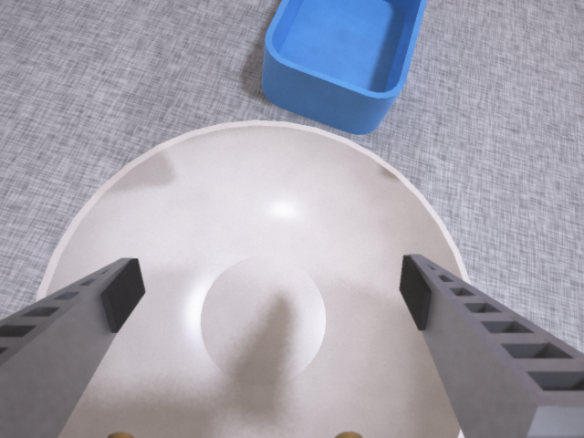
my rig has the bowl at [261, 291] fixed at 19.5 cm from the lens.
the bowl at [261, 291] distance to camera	19.5 cm
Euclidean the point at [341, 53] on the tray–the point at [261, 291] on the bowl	19.2 cm
